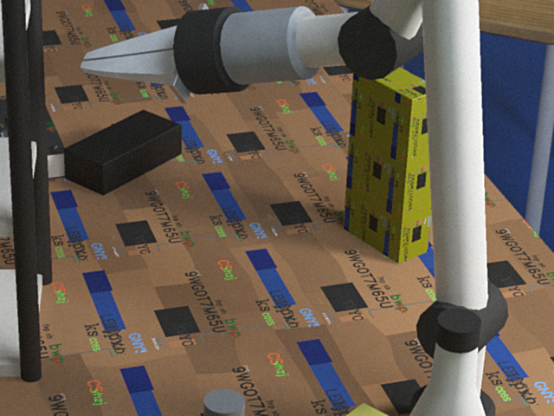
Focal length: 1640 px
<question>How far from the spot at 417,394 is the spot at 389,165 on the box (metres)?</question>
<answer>0.3</answer>
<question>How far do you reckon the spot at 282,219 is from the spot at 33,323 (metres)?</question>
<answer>0.4</answer>
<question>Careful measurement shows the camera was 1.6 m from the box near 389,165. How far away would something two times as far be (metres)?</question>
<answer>3.2</answer>
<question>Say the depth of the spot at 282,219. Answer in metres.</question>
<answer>1.7</answer>
